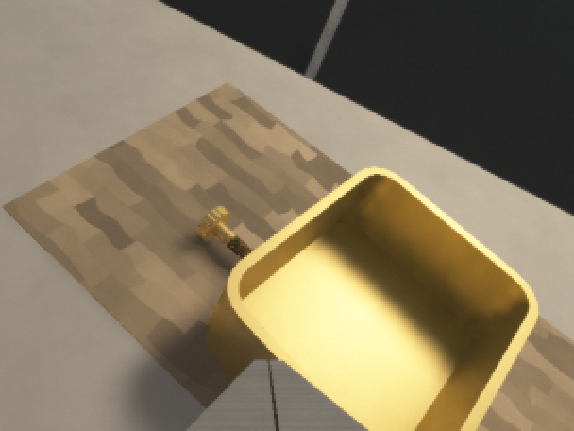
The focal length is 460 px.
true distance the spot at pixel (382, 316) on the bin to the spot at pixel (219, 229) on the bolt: 0.14 m.
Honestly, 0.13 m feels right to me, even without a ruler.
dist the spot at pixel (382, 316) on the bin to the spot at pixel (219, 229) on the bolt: 0.14 m.
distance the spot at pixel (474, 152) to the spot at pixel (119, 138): 1.97 m.
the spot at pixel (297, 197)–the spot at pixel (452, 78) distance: 2.28 m.
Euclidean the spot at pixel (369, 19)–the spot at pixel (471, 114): 0.77 m.
